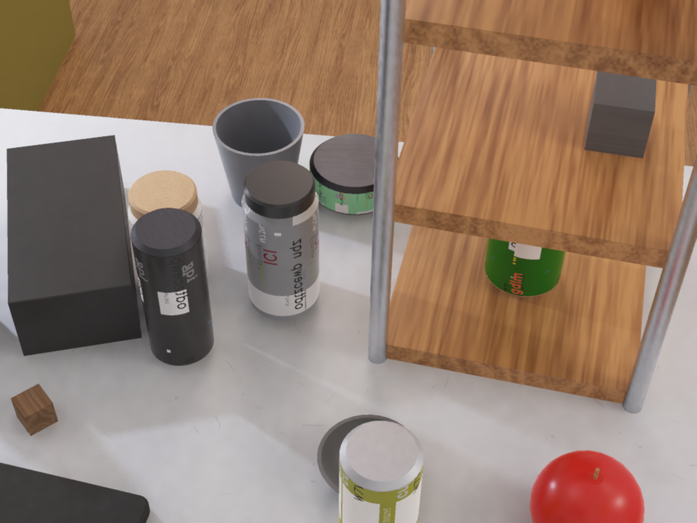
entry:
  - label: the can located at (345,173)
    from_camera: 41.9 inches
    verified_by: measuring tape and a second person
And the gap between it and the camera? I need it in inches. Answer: 41.9 inches
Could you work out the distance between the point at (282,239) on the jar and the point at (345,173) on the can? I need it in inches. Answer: Roughly 7.1 inches
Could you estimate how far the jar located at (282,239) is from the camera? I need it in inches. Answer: Roughly 35.6 inches
